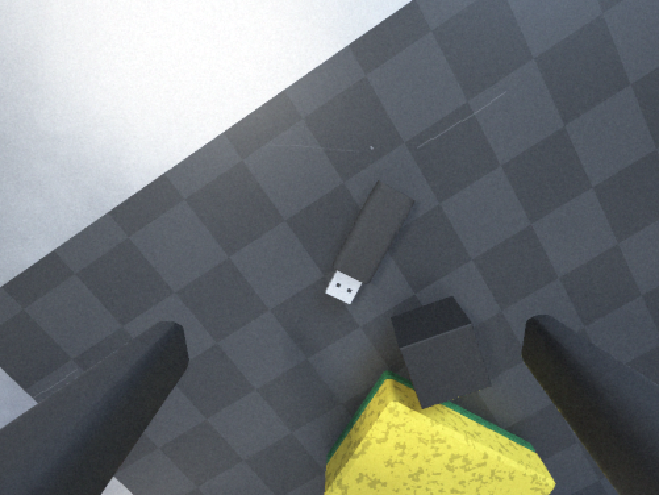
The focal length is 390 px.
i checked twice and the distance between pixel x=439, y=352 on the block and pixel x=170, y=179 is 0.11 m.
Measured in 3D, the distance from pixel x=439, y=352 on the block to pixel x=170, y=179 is 0.11 m.
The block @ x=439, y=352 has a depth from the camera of 0.127 m.
